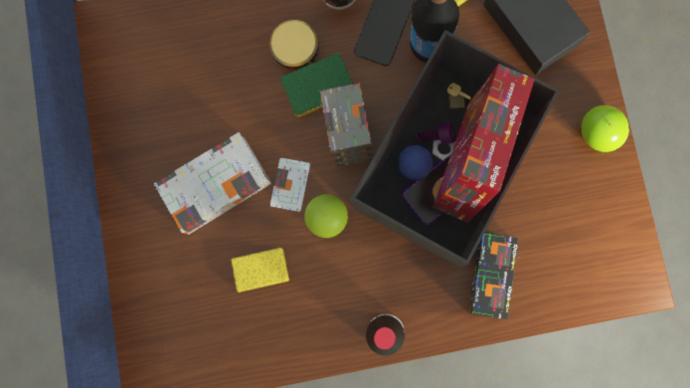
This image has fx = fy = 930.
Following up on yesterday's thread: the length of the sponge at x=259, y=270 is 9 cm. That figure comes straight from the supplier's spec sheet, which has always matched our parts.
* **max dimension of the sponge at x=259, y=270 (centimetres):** 9
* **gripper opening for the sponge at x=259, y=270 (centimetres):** 6
